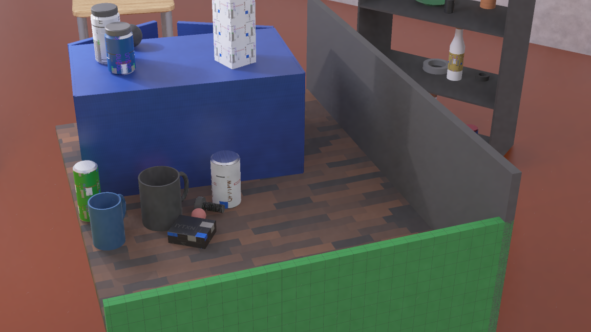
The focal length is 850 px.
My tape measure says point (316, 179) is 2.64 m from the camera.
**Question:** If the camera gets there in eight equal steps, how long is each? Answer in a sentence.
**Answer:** That would be 0.33 m.

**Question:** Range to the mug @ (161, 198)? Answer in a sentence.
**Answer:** That's 2.33 m.

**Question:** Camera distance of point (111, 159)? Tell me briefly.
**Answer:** 2.48 m.

